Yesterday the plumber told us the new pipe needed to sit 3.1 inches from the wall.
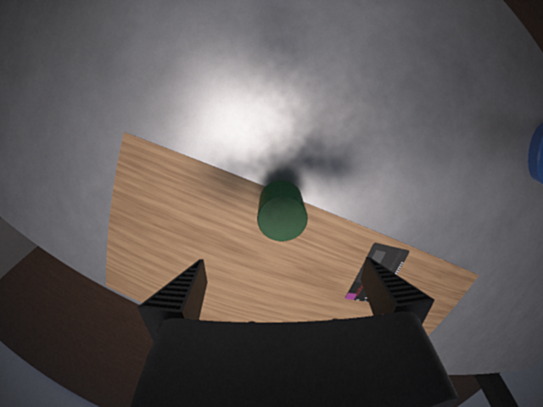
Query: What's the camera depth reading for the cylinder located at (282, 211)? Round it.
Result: Roughly 8 inches from the viewpoint.
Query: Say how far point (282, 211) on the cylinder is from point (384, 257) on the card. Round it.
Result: roughly 6 inches
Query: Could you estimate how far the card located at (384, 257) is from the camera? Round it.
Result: Roughly 11 inches.
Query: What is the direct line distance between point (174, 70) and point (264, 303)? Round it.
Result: About 11 inches apart.
